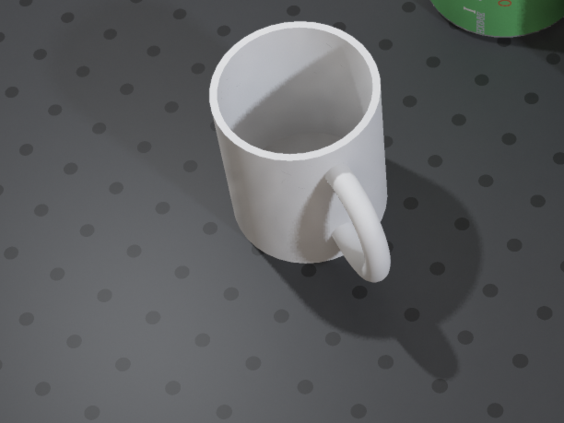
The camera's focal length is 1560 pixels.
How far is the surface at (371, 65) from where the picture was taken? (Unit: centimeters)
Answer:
60.9 centimetres
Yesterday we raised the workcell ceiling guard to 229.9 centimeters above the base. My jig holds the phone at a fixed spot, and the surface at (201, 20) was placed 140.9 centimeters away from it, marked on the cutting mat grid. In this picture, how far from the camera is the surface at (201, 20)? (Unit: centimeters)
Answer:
140.9 centimetres
